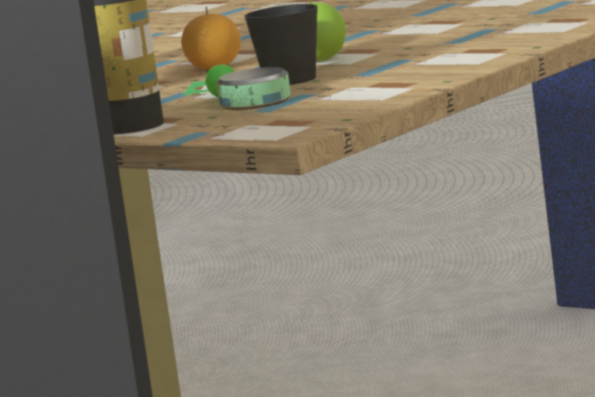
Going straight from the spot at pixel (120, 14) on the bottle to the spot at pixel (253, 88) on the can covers 0.6 ft.
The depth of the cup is 9 ft.
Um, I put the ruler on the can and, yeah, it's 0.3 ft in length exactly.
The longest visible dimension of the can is 0.3 ft.
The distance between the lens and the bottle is 9.2 ft.
